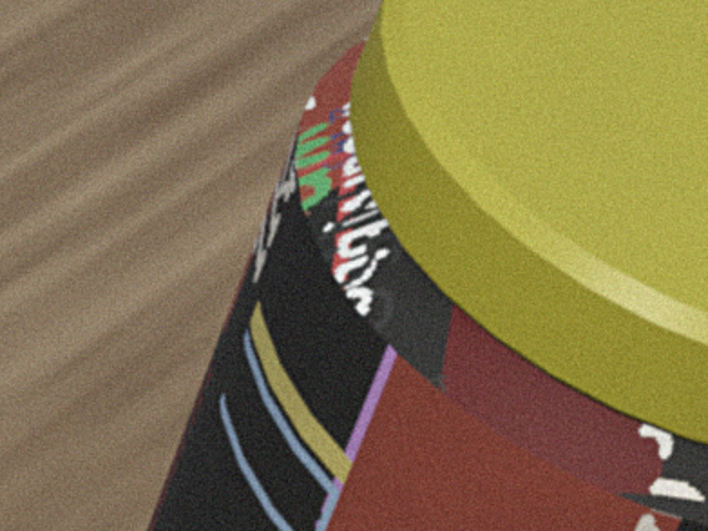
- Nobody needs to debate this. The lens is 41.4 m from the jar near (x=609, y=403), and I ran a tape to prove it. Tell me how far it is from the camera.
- About 41.4 centimetres, going by the photo. Is 41.4 m a typo?
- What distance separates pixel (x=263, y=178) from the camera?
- 66.7 centimetres
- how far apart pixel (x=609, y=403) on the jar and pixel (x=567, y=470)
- 0.8 centimetres
